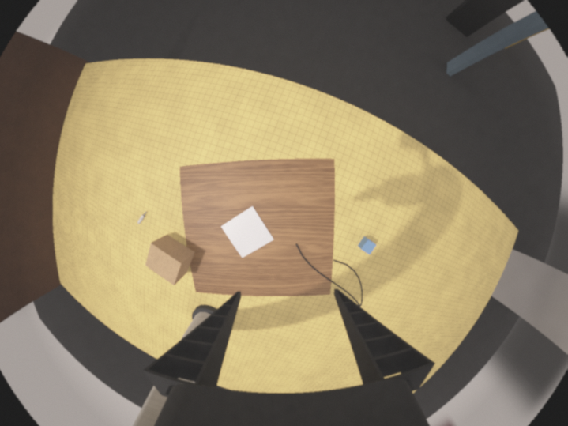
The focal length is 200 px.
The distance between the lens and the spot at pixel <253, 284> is 0.449 meters.
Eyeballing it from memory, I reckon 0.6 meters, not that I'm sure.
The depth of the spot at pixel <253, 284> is 0.449 meters.
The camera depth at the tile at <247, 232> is 0.425 meters.
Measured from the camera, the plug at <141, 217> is 0.418 meters away.
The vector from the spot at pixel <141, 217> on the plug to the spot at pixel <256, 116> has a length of 0.368 meters.
